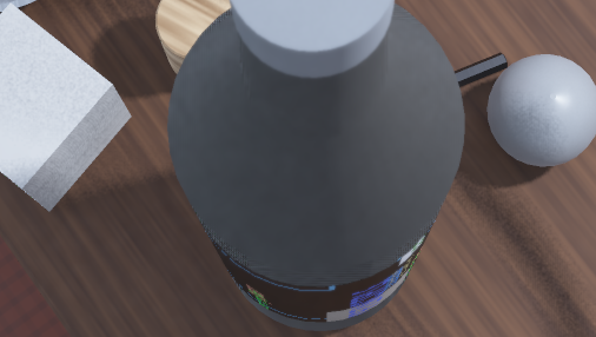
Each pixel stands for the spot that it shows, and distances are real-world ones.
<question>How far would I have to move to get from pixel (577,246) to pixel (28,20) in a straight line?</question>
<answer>Approx. 8.9 in</answer>
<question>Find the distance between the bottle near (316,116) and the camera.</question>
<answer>Approx. 10.8 in</answer>
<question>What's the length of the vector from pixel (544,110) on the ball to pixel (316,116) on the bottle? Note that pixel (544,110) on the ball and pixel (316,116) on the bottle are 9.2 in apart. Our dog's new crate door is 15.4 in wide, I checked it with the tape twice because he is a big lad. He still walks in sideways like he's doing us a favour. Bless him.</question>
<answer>9.2 in</answer>
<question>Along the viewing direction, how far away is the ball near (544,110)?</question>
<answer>Approx. 19.3 in</answer>
